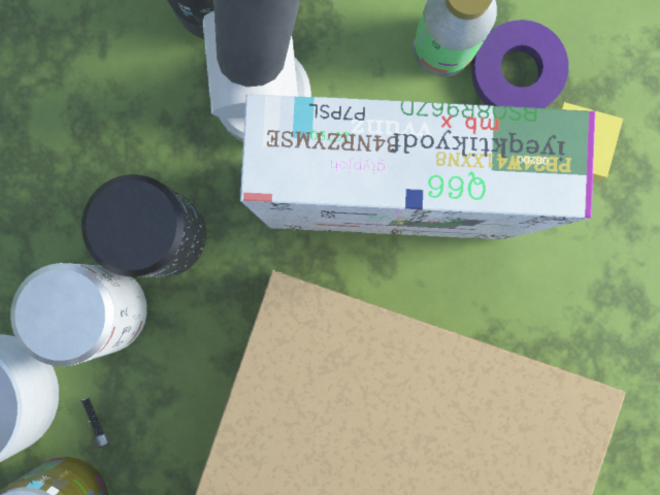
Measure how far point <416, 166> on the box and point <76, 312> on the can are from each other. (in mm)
Approximately 255mm.
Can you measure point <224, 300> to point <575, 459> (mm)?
Approximately 280mm.
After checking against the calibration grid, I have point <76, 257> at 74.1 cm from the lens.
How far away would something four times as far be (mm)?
2964mm.
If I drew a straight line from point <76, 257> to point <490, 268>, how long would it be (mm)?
Approximately 316mm.
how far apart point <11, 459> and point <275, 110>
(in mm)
Approximately 397mm.
